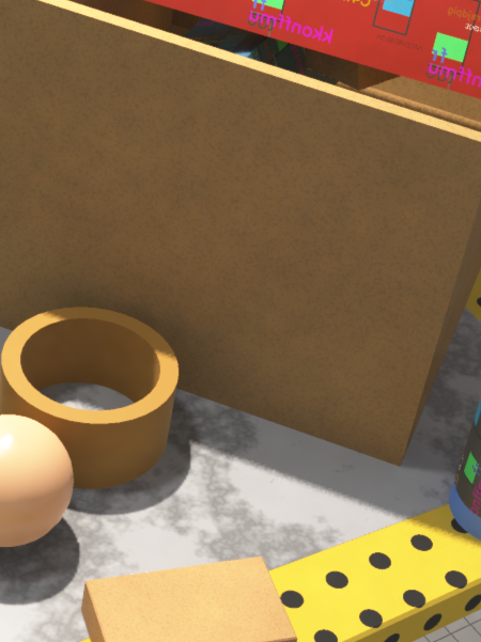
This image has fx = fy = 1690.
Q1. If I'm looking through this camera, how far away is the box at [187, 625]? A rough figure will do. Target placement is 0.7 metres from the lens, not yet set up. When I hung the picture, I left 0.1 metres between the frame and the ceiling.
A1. 0.82 metres

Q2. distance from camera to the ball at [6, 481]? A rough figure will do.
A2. 0.83 metres

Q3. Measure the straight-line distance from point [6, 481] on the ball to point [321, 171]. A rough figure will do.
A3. 0.22 metres

